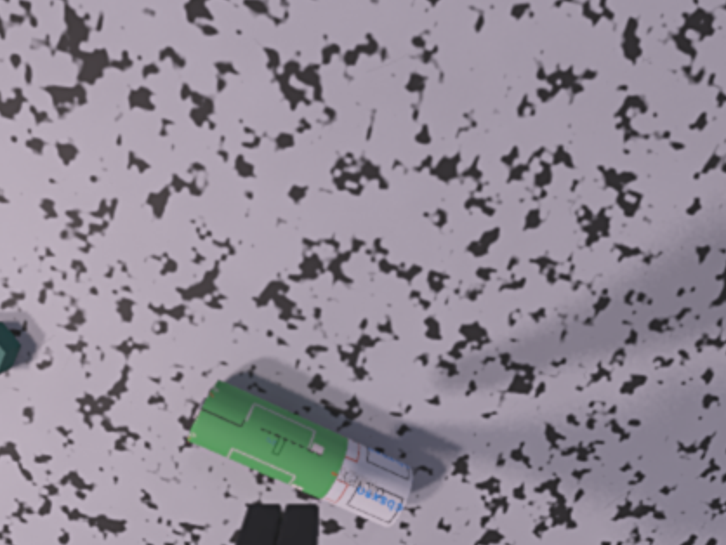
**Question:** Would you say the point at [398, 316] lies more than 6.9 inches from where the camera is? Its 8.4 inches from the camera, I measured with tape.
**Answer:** yes

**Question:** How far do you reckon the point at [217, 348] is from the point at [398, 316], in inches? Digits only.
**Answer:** 3.1

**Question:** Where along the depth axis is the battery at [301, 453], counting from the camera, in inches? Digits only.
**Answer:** 7.6

